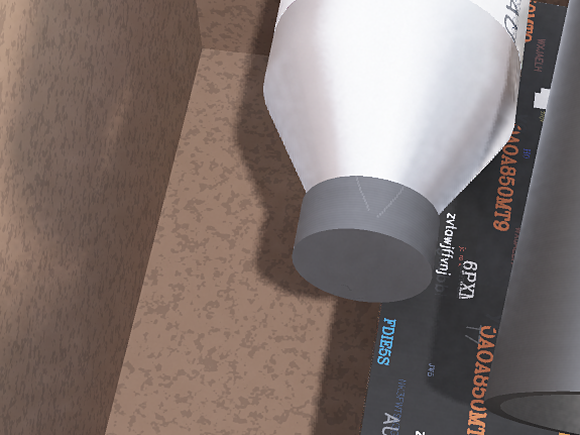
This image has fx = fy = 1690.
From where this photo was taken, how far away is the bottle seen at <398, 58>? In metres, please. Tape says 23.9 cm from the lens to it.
The distance between the lens and the bottle seen at <398, 58> is 0.239 metres.

